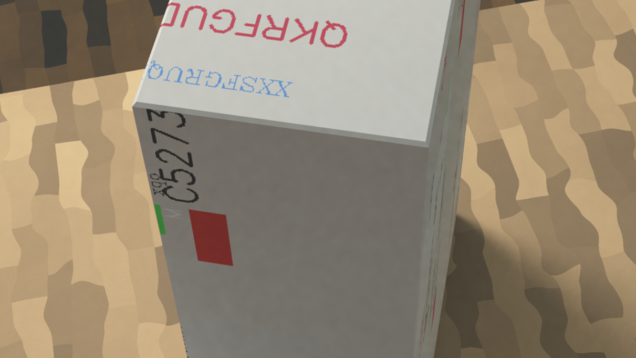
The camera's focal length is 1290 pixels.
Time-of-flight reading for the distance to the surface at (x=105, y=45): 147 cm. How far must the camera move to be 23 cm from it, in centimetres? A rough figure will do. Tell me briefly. Going by the figure you gave, it's 124 cm.
